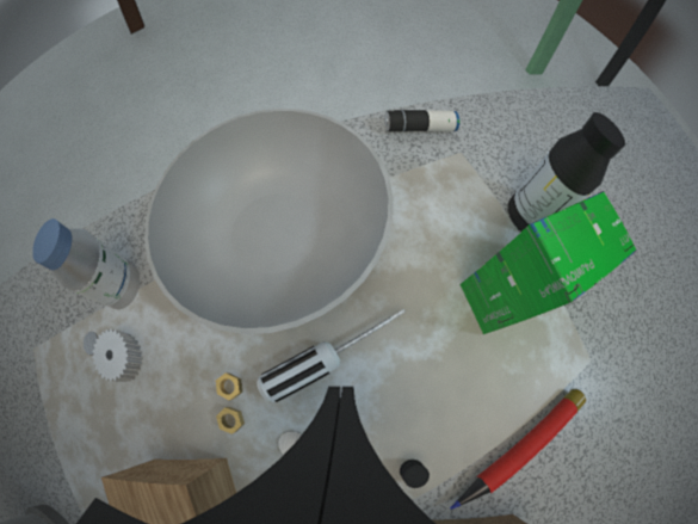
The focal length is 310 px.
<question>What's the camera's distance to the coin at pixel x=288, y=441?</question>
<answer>17.3 centimetres</answer>
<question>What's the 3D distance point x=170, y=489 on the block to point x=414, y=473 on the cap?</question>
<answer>14.1 centimetres</answer>
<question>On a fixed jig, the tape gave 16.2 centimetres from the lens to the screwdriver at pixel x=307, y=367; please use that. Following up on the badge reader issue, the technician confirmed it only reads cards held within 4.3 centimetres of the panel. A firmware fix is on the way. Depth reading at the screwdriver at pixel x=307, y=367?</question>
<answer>16.2 centimetres</answer>
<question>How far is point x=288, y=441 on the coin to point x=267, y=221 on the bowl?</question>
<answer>14.6 centimetres</answer>
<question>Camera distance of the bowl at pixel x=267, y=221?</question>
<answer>20.9 centimetres</answer>
